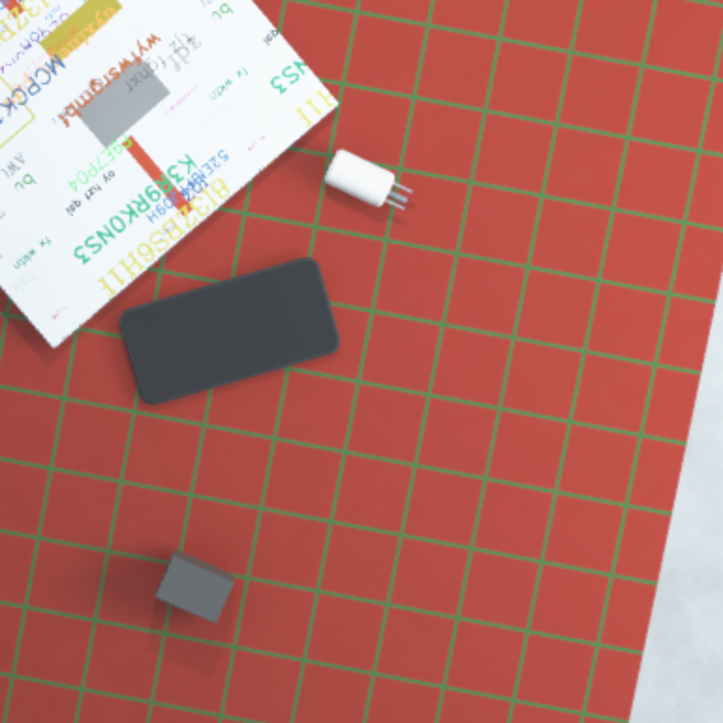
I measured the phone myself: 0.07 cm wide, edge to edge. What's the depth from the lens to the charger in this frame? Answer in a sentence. It's roughly 1.51m from the lens.
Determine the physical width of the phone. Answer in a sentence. That 0.07 cm doesn't fit this picture. I'd estimate 0.07m.
